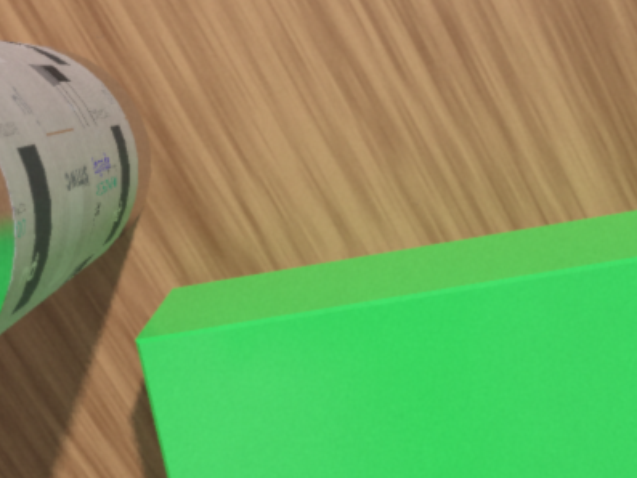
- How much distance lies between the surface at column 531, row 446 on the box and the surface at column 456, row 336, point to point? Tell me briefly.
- Just about 2.7 centimetres.
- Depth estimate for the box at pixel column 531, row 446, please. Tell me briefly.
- 17.1 centimetres or so.
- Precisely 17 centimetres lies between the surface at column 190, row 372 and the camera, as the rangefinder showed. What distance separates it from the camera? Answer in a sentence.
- That's 17 centimetres.
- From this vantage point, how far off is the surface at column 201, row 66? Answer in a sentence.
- It's 20.4 centimetres away.
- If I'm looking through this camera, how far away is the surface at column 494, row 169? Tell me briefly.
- Depth: 20.7 centimetres.
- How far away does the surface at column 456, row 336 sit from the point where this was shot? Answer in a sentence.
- That's 16.8 centimetres.
